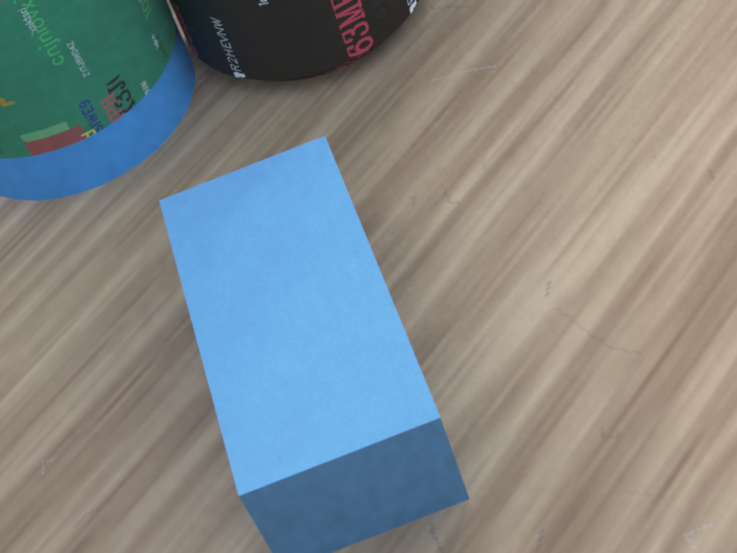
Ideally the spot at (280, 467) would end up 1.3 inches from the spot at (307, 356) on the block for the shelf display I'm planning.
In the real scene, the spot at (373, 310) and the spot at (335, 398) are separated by 0.8 inches, point to point.
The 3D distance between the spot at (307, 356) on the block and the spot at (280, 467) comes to 0.9 inches.
